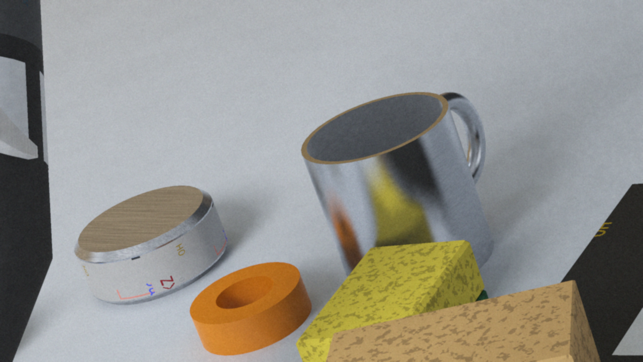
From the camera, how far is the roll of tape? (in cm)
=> 87.1 cm
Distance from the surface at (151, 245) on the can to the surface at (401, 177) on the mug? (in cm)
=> 18.2 cm
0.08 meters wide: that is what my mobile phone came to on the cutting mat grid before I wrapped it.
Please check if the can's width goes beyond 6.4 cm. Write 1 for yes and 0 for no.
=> 1
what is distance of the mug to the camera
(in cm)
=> 83.7 cm
